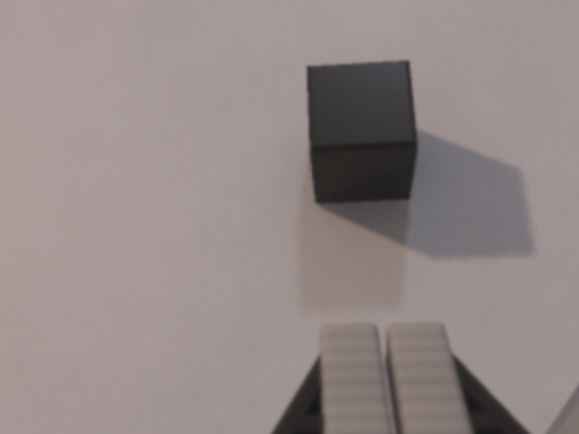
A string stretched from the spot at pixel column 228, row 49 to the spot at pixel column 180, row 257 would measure 59 mm.
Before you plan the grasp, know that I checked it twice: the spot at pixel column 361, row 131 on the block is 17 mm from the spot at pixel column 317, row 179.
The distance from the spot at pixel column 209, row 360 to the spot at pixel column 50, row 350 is 34 mm.
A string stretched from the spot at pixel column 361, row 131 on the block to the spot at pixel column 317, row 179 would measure 17 mm.
